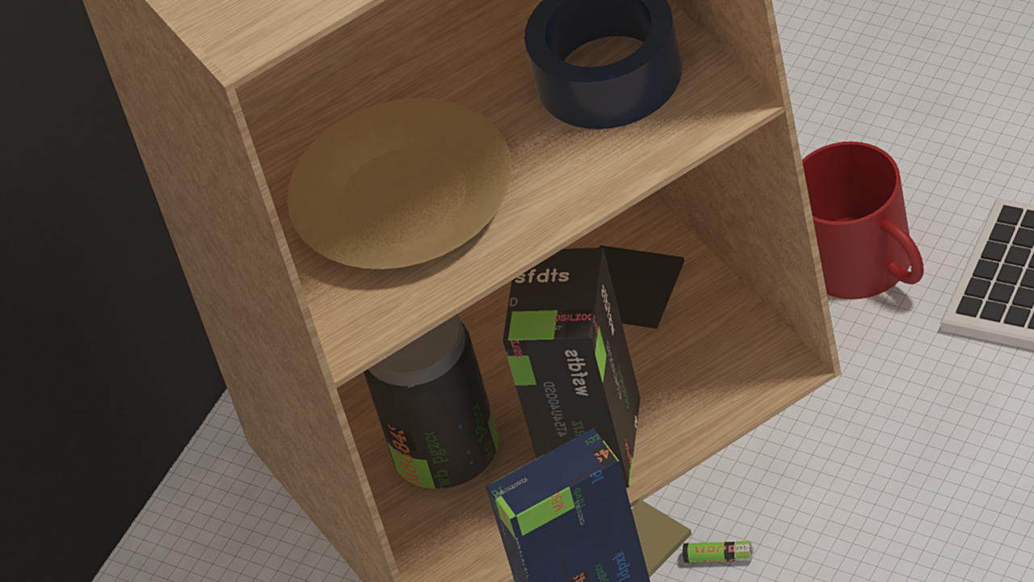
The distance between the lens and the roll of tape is 271cm.
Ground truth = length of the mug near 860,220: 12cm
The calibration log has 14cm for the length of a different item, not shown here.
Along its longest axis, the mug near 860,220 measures 12cm.
